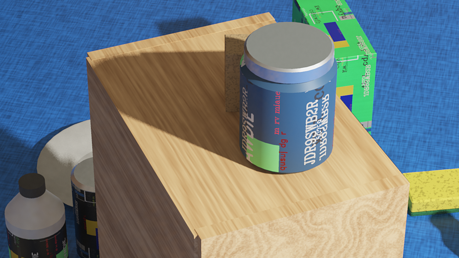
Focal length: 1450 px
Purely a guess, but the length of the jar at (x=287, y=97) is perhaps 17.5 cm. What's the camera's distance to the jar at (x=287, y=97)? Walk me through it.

True size ≈ 12.9 cm
Edge pixels: (287, 173), (288, 22)
Size in the image = √((288 - 287)² + (173 - 22)²) = 151 px
Distance from the camera = focal length × true size / size in the image = 1450 × 12.9 / 151 = 123.9 cm
